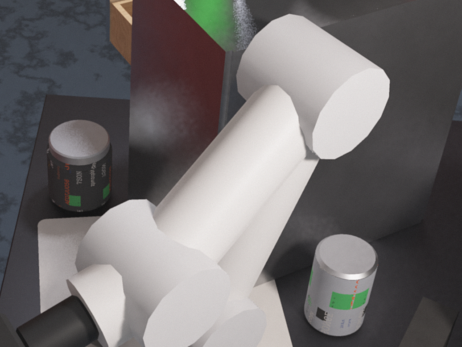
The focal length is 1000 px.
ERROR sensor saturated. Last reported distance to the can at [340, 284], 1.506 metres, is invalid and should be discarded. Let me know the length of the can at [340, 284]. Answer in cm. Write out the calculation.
Depth: about 121.5 cm
Edges: (327, 334), (352, 235)
Size in pixels = sqrt((352 - 327)^2 + (334 - 235)^2) = 102 px
Actual size = depth * size in pixels / focal length = 121.5 * 102 / 1000 = 12.4 cm
